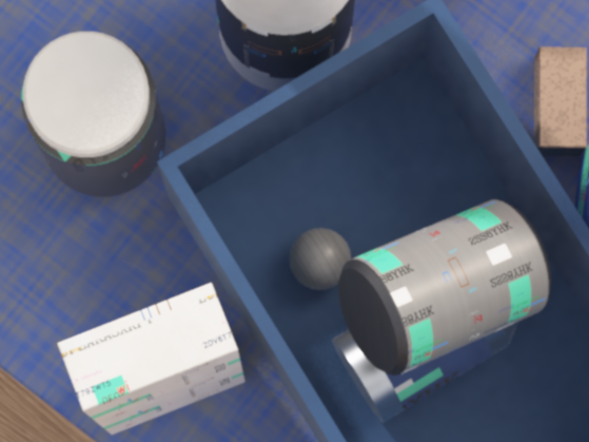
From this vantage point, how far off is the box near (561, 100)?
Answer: 1.42 meters.
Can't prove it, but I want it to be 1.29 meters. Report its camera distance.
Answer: 1.42 meters.
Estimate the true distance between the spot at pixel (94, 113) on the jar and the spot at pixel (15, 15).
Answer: 0.18 meters.
